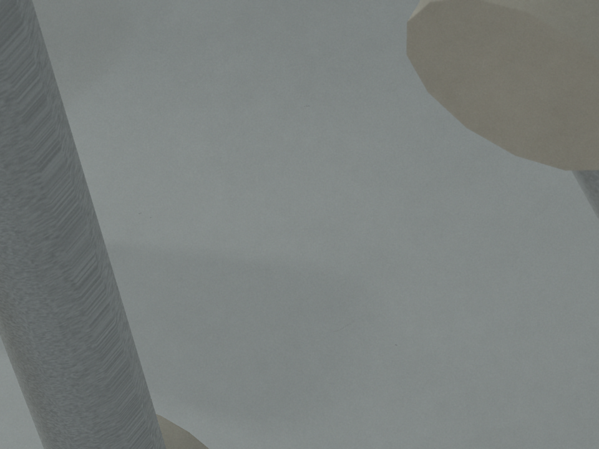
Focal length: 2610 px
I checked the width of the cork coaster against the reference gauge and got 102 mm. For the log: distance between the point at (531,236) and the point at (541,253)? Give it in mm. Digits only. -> 12
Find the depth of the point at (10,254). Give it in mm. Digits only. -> 848
